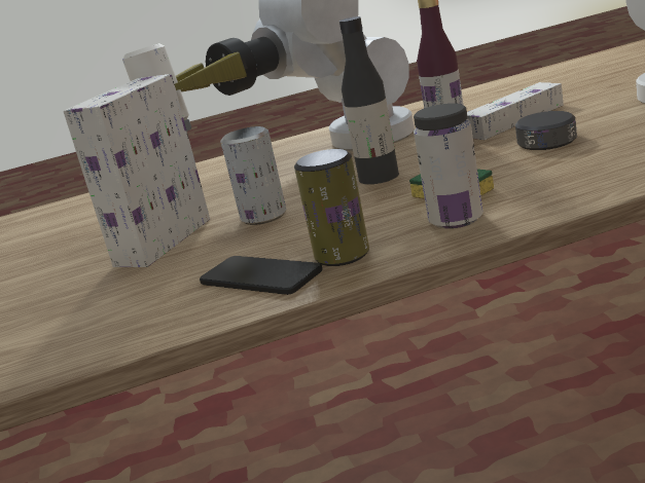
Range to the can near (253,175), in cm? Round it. 112
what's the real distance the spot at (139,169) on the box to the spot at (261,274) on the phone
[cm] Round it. 23
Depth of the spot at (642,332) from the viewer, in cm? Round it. 208
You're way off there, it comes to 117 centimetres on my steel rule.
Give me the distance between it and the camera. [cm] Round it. 117
